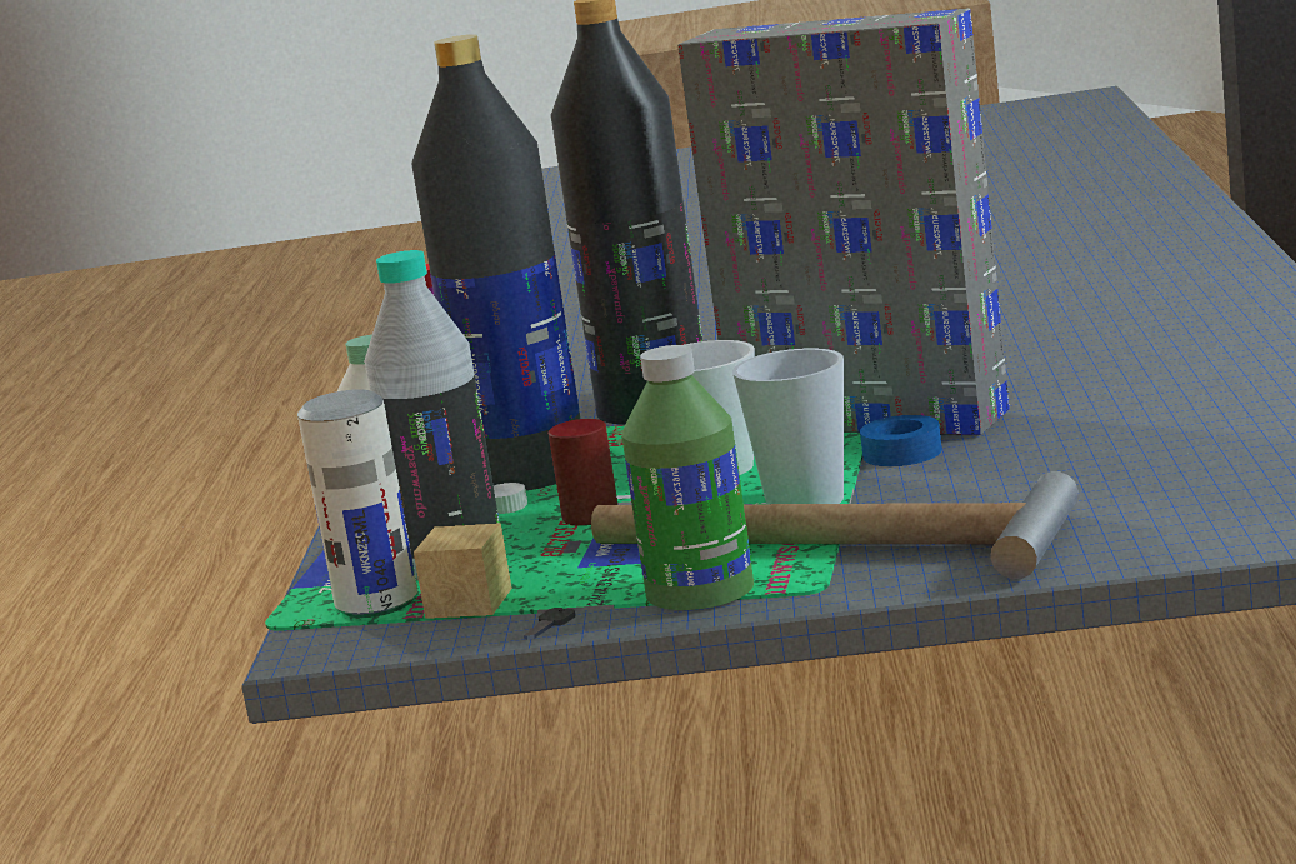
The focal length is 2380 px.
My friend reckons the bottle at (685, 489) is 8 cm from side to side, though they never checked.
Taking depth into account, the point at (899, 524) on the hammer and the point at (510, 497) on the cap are 30 cm apart.
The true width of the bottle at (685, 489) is 6 cm.
